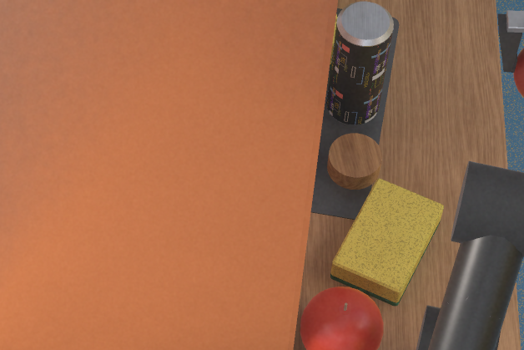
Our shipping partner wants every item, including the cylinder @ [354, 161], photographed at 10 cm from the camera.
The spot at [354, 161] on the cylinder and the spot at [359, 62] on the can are 10 cm apart.
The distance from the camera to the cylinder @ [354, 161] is 148 cm.
